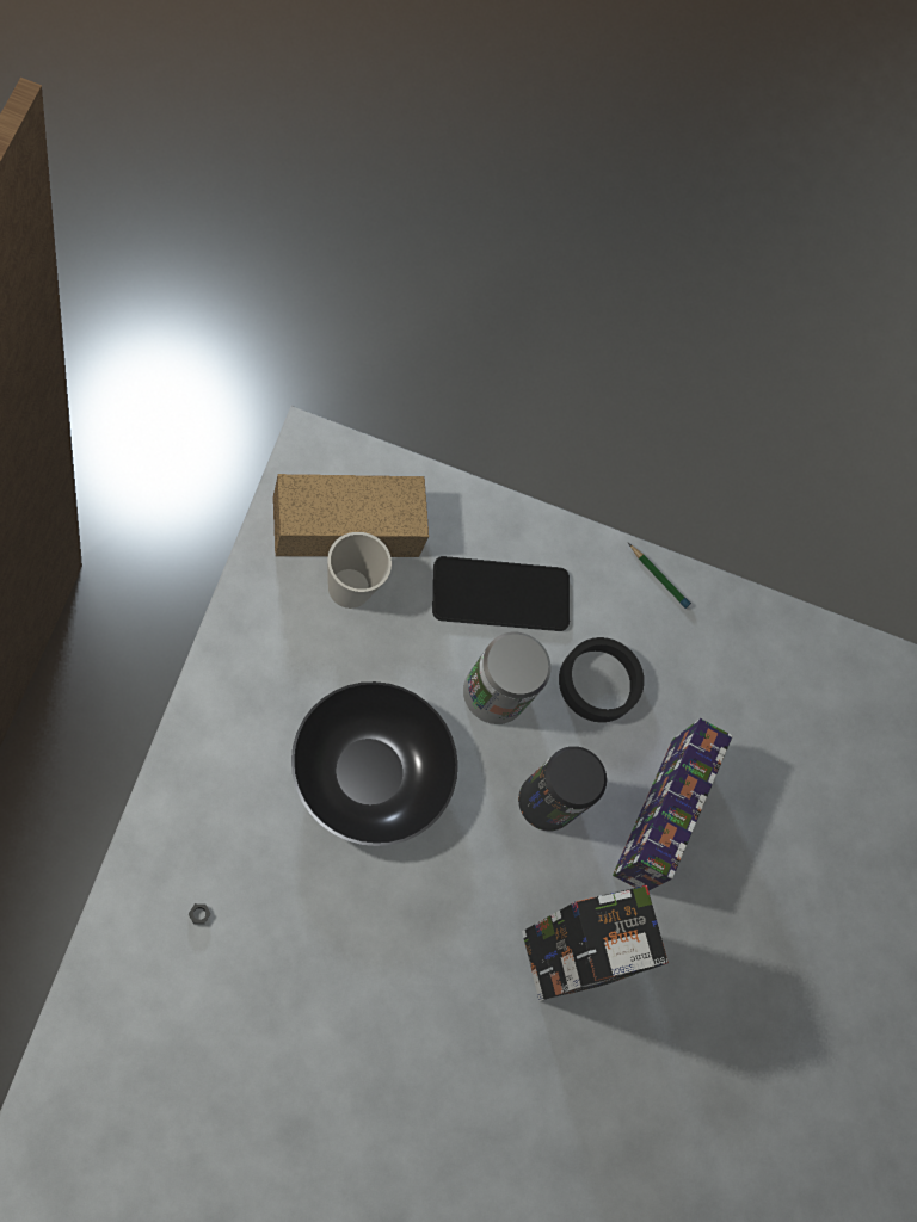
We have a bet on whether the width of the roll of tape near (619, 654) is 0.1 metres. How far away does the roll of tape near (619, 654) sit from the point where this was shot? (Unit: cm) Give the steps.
True size ≈ 9.1 cm
Edges: (571, 653), (632, 707)
Apparent size = sqrt((632 - 571)^2 + (707 - 653)^2) = 81 px
Focal length ≈ 1480 px
Distance = focal length * true size / apparent size = 1480 * 9.1 / 81 = 166.3 cm
